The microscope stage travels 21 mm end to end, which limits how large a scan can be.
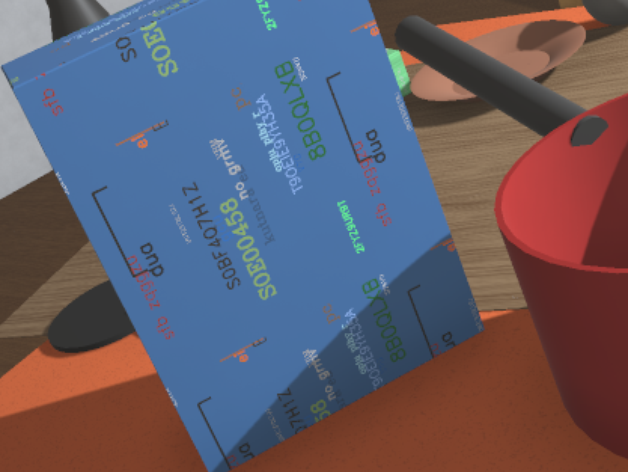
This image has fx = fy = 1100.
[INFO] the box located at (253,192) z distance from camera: 498 mm
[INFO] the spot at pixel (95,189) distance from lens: 473 mm
